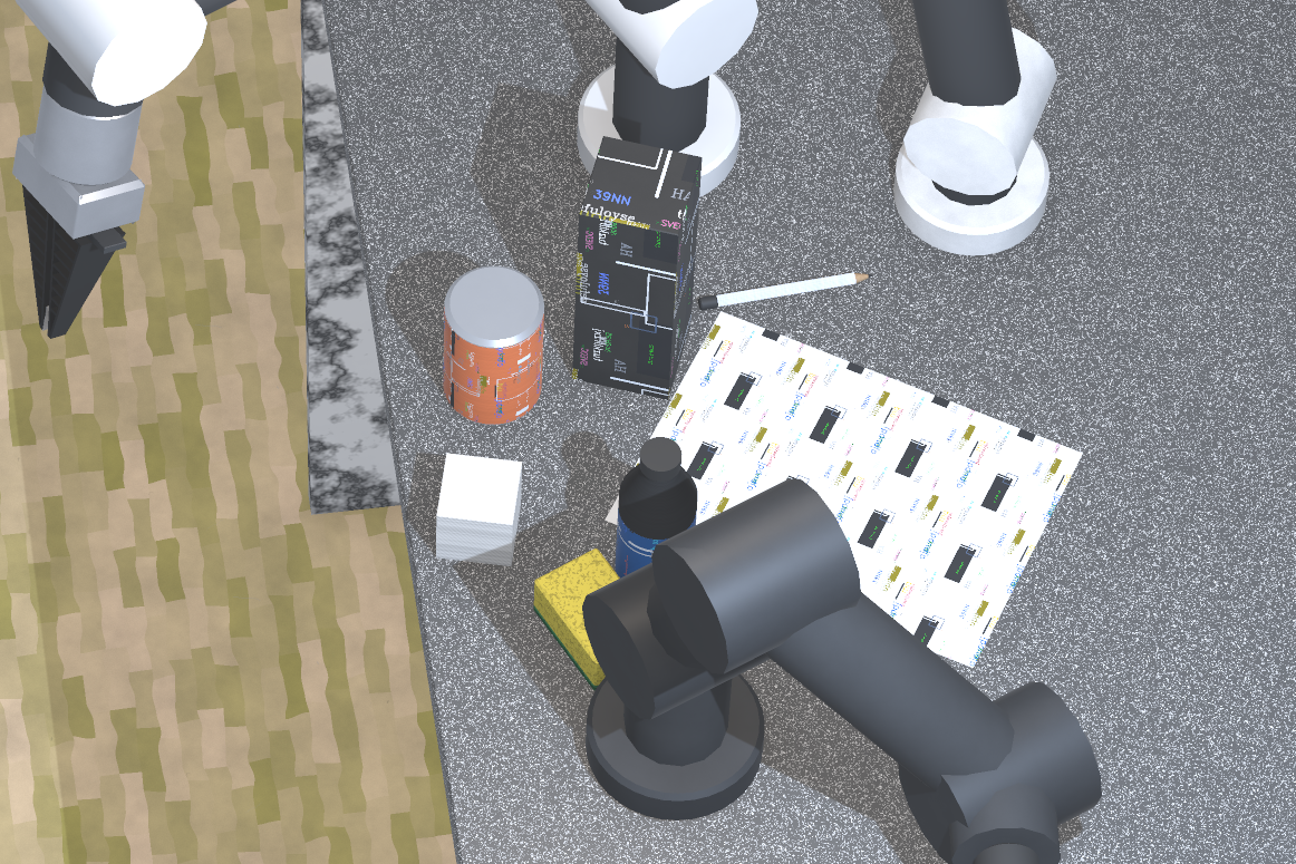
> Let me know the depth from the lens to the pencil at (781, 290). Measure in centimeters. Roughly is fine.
510
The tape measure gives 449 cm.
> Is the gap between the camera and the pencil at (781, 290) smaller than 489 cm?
Yes
